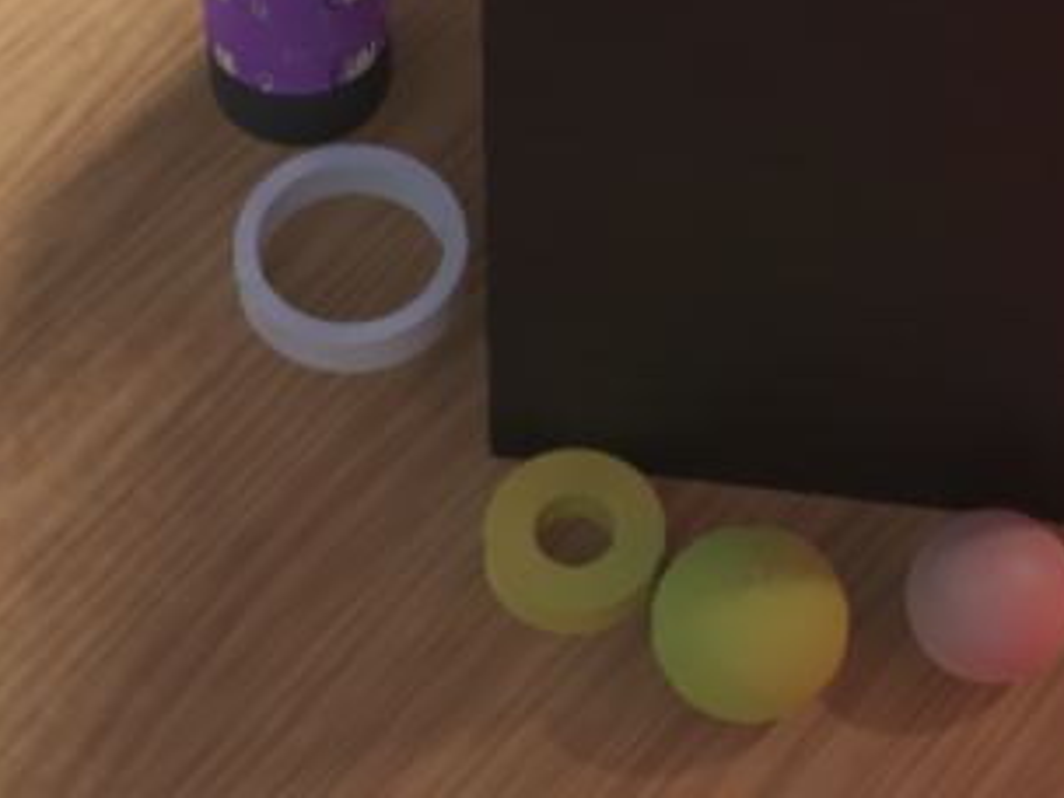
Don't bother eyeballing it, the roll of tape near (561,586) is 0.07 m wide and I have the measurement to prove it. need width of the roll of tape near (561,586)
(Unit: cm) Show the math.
Real span ≈ 7.0 cm (given)
So the width is 7.0 cm.
